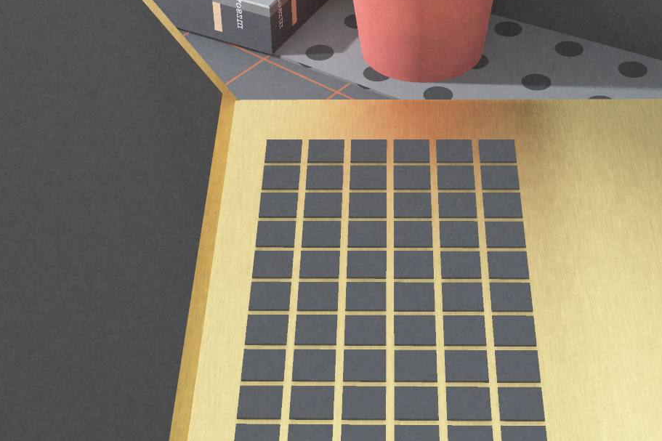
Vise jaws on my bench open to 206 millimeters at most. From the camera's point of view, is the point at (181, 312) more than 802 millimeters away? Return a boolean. false
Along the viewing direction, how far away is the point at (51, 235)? about 499 millimeters
